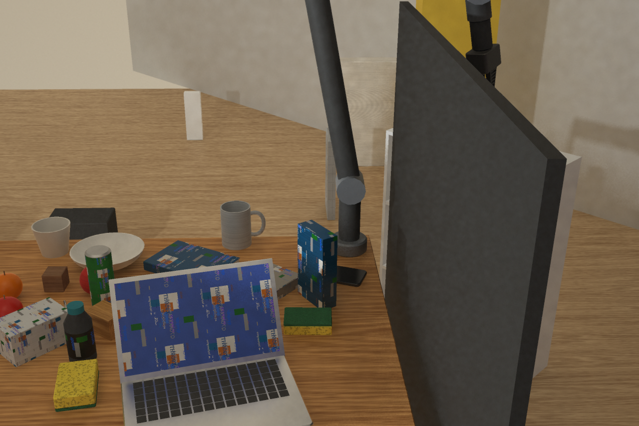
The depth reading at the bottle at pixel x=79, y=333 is 136.3 cm.
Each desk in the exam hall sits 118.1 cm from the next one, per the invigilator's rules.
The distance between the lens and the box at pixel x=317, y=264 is 153.9 cm.
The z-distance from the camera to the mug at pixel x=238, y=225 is 179.7 cm.
